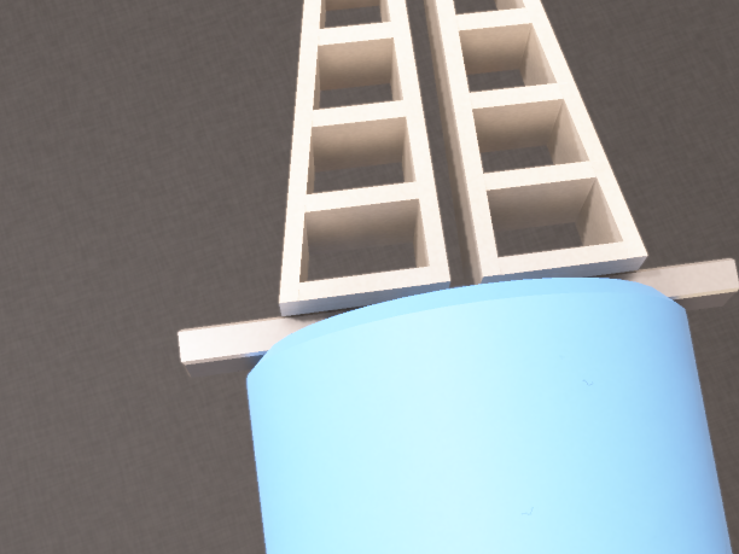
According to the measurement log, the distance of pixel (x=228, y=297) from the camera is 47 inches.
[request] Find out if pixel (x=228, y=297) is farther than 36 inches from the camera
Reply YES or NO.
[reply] YES.
